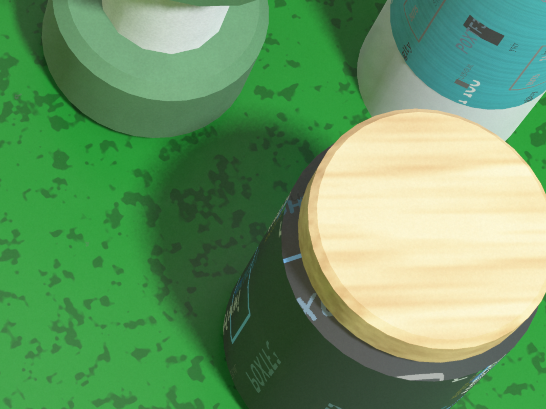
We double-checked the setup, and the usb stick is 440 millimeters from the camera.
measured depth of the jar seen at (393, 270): 510 millimeters
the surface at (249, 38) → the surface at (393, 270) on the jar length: 127 millimeters
